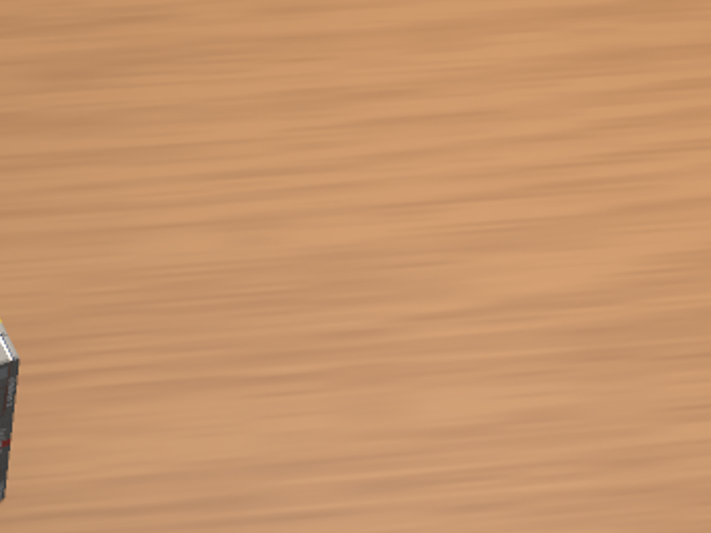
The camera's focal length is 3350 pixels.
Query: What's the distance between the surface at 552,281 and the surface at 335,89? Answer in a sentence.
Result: A straight line from the surface at 552,281 to the surface at 335,89 would be 0.111 m long.
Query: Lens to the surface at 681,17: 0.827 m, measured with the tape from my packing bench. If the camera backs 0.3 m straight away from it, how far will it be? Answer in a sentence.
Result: That comes to 1.127 m.
